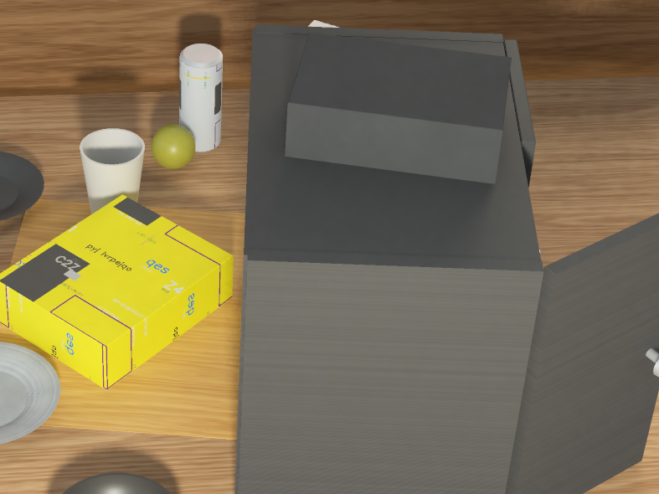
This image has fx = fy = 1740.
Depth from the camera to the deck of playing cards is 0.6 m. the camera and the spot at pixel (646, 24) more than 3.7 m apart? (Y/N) N
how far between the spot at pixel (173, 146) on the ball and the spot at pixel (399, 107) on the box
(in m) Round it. 0.6
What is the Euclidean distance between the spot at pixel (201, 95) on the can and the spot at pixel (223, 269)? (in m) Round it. 0.3
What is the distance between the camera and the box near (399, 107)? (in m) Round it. 1.6
